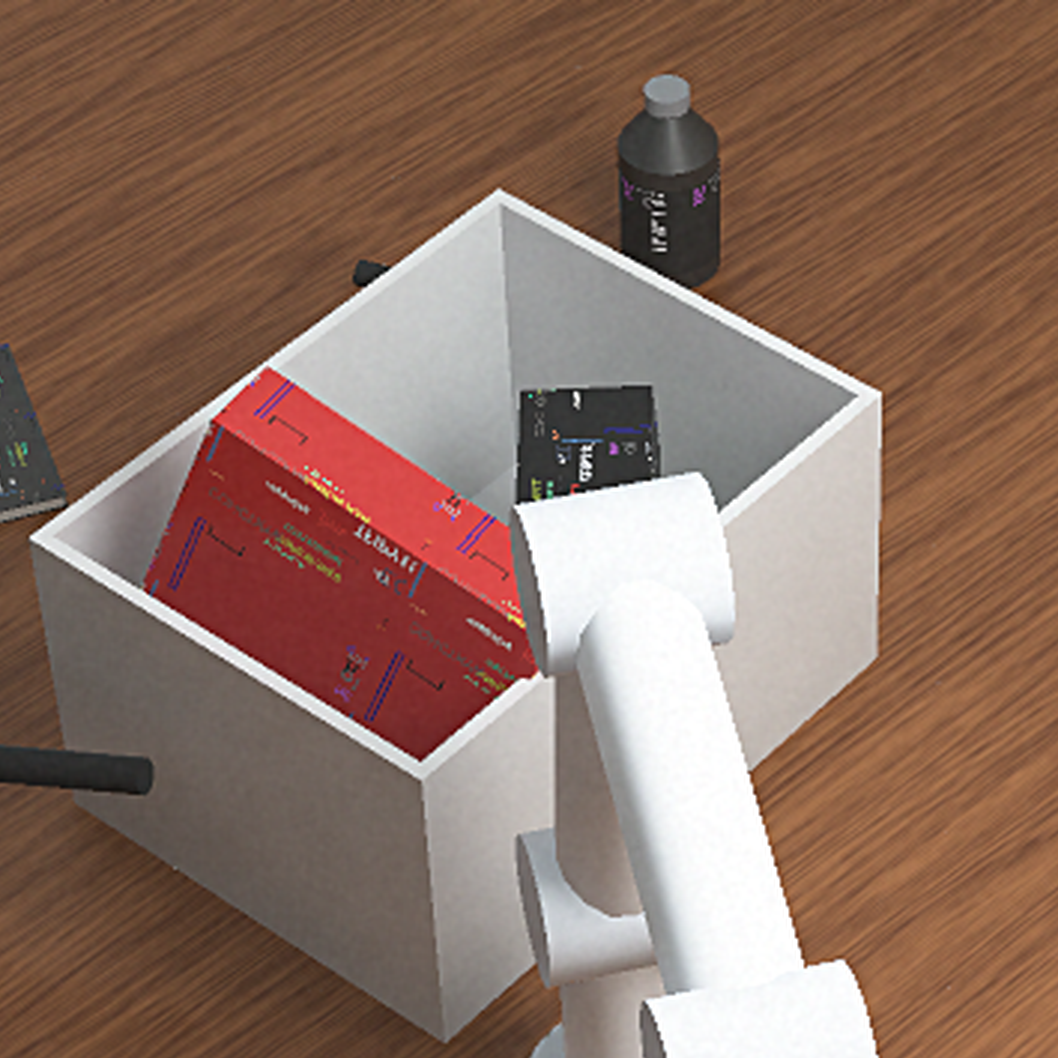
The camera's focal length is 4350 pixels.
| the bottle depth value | 289cm |
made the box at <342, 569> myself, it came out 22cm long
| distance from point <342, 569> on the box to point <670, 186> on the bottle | 59cm |
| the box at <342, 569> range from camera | 242cm |
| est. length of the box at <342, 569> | 22cm |
